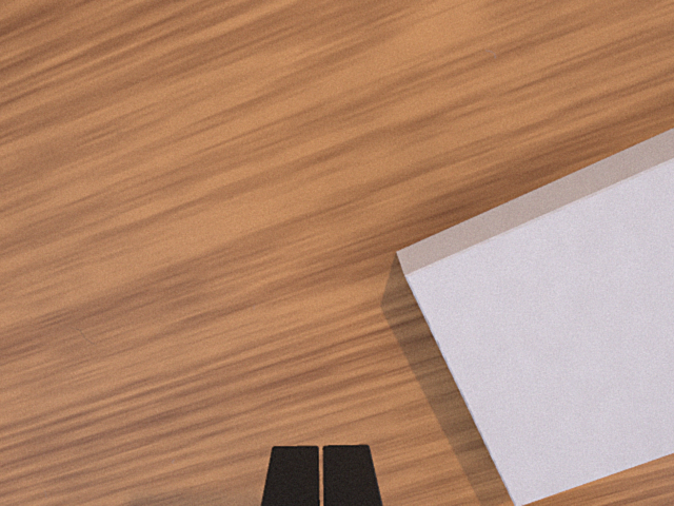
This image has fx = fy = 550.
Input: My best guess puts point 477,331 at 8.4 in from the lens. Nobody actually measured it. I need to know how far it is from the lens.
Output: 8.2 in
